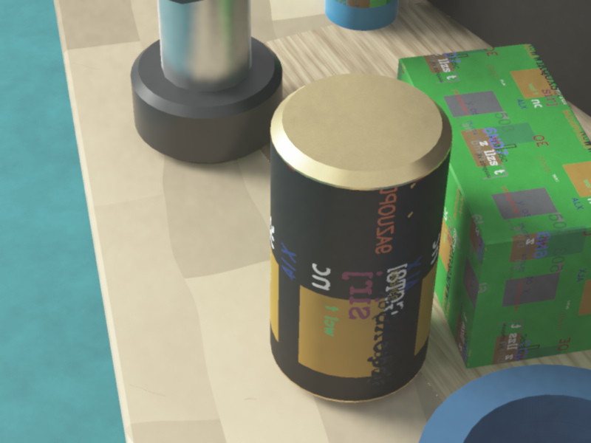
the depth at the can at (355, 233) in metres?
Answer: 0.468 metres
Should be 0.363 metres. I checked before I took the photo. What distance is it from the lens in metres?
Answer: 0.363 metres
